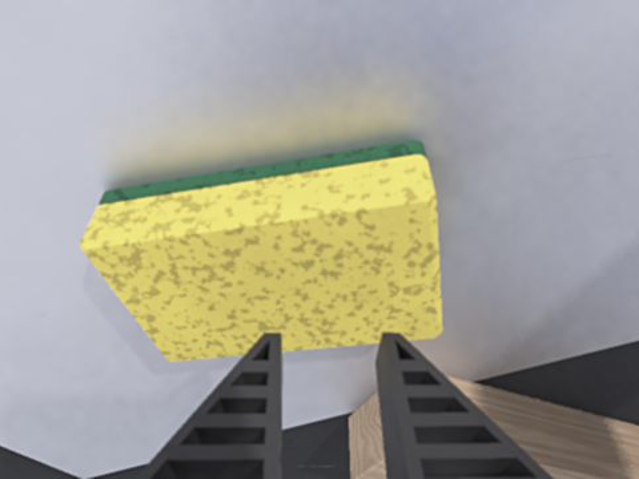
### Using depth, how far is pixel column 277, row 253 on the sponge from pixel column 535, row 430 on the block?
Estimated: 16.8 cm.

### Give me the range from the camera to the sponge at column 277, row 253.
Maybe 14 cm.

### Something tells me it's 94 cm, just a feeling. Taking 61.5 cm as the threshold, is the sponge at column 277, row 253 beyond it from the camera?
no

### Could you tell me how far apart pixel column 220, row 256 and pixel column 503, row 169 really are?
The distance is about 8.7 cm.

